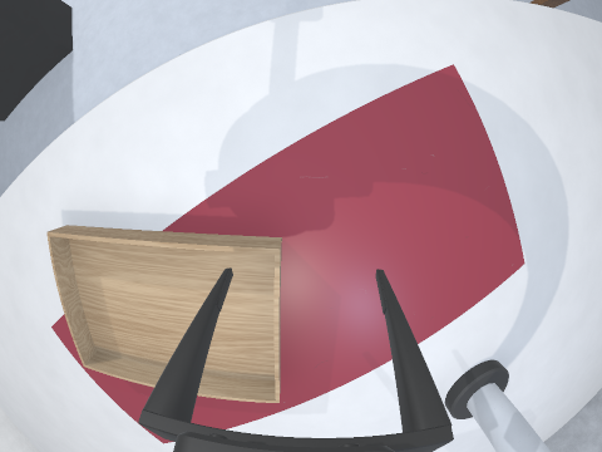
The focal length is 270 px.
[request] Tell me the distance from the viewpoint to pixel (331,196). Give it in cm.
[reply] 19.5 cm.
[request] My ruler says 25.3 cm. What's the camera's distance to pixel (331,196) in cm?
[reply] 25.3 cm.
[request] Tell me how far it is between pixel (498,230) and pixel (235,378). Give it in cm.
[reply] 37 cm.
